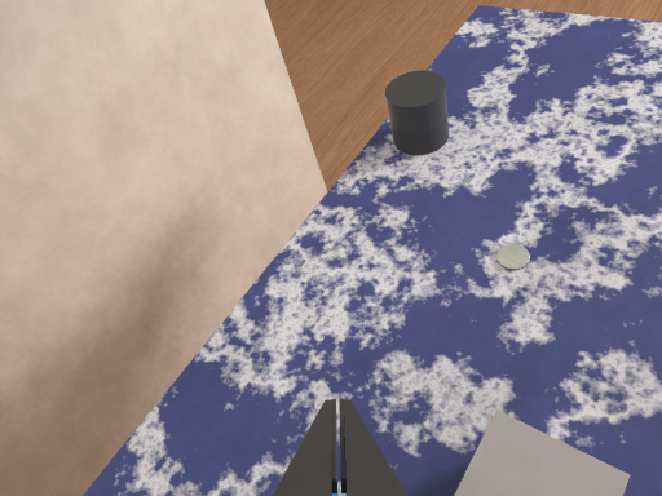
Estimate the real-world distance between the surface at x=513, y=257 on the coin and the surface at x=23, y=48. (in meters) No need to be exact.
Approximately 0.46 m.
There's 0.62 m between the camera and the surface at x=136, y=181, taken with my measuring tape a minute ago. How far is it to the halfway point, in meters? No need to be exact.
Going by the figure you gave, it's 0.31 m.
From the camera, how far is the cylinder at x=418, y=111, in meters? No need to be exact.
Depth: 0.37 m.
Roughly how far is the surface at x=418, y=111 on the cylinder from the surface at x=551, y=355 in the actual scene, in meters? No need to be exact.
I get 0.19 m.
